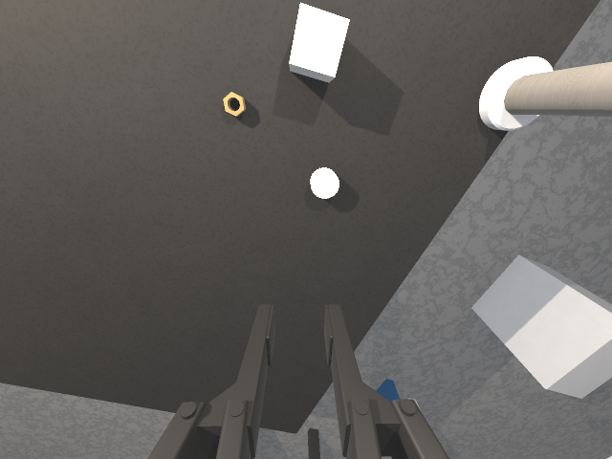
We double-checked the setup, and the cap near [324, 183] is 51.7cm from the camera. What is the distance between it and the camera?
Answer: Depth: 51.7cm.
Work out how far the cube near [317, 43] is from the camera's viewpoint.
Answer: Depth: 37.7cm.
